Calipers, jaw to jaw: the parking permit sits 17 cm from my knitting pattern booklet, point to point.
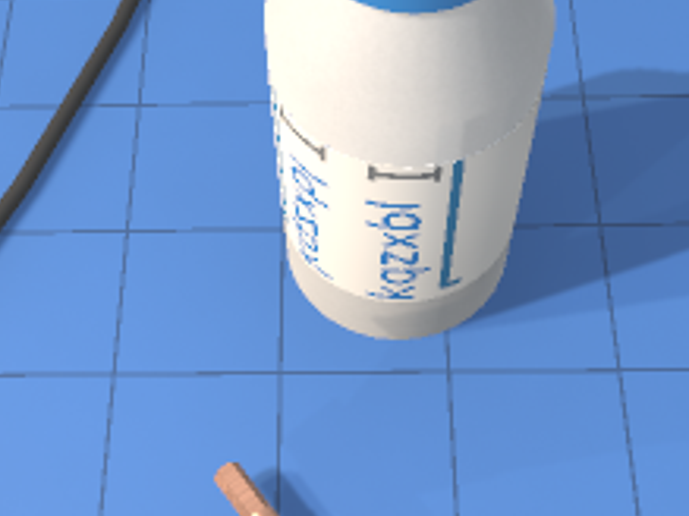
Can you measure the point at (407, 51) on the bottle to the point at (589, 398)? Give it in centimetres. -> 8.6 centimeters
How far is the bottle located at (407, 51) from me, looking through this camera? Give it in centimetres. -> 16 centimeters
